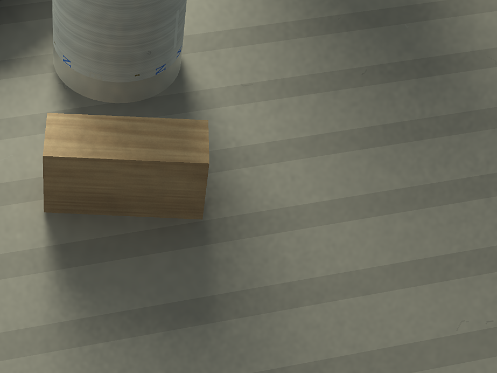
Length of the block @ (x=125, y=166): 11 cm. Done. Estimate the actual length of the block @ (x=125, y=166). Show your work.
Physical size ≈ 11.0 cm, as given
Answer: 11.0 cm
